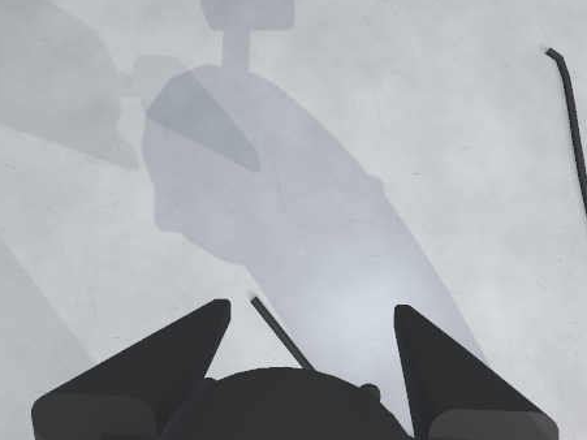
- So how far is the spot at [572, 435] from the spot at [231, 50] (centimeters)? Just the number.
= 29
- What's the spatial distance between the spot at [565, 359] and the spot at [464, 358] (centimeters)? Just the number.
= 15.1
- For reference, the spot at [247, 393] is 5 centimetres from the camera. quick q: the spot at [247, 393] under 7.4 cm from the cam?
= yes
